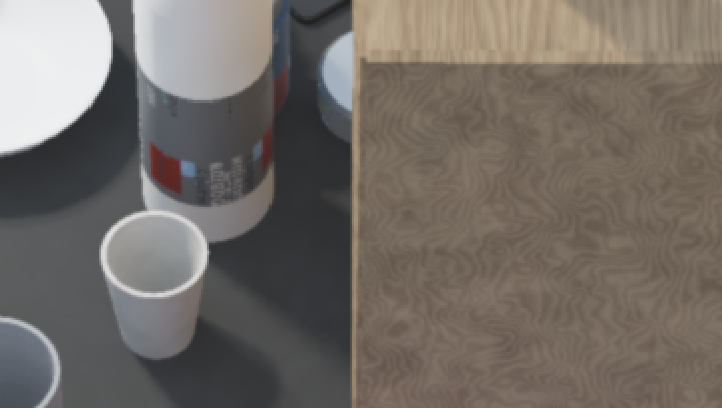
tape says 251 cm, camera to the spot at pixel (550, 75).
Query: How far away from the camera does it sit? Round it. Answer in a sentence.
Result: The stated value is 251 cm.
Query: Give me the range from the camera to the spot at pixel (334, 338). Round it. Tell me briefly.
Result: 312 cm.
